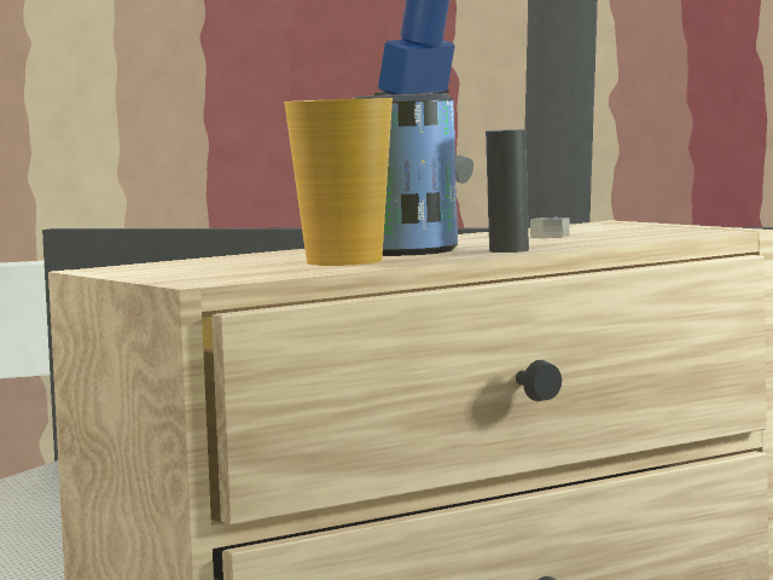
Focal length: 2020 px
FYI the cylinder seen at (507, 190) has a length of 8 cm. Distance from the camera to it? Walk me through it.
Physical size ~ 8.0 cm (your figure)
Edge pixels: (505, 129), (509, 251)
Size in the image = sqrt((509 - 505)**2 + (251 - 129)**2) = 122 px
Depth = focal length * physical size / size in the image = 2020 * 8.0 / 122 = 132.5 cm
